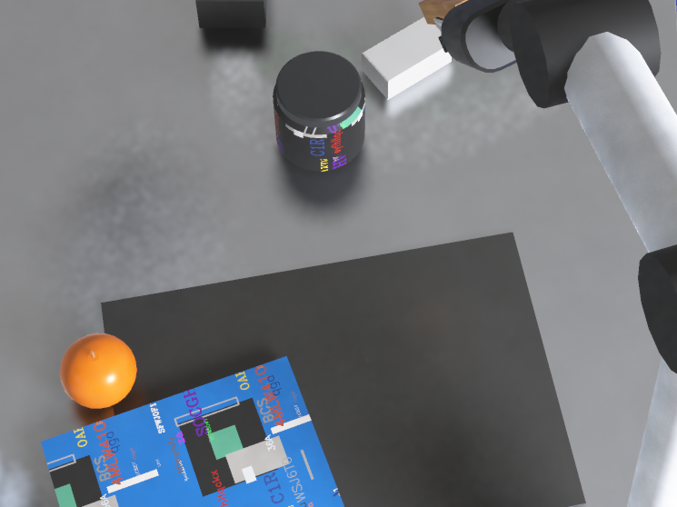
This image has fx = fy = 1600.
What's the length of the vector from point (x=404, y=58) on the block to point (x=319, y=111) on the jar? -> 0.15 m
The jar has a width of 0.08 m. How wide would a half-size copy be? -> 0.04 m
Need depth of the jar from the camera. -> 1.4 m
